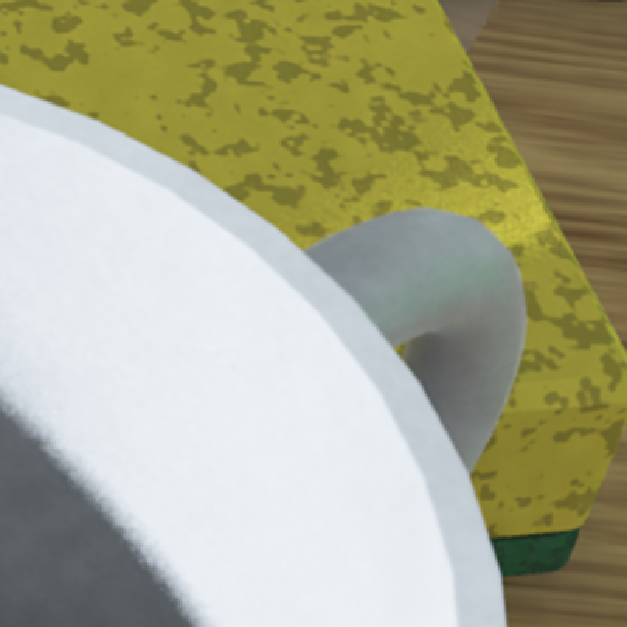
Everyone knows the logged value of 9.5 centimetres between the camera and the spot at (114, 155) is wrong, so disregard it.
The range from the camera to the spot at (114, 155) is 15 centimetres.
